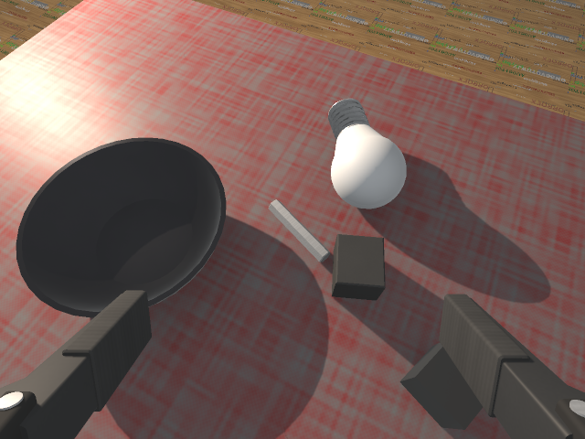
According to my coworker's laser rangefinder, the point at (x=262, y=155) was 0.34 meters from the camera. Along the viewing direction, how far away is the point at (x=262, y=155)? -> 0.34 meters from the camera.
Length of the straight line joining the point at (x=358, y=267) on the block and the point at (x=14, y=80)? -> Straight line: 0.433 meters.
